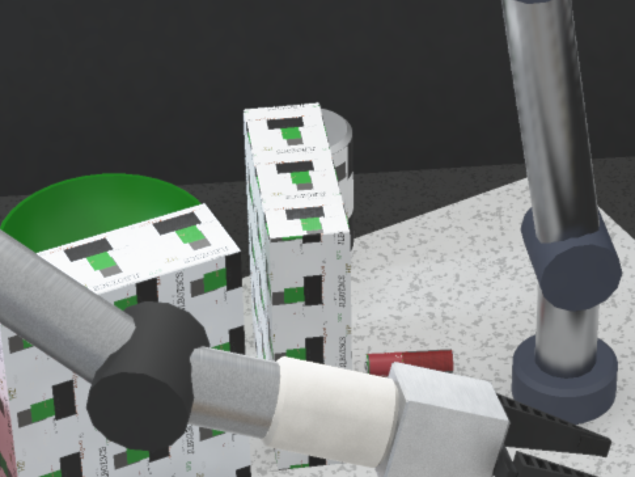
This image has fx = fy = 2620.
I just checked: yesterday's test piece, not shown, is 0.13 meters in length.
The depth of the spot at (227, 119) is 2.43 meters.
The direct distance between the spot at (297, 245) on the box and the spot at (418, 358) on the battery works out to 0.23 meters.
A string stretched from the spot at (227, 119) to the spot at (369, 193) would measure 0.3 meters.
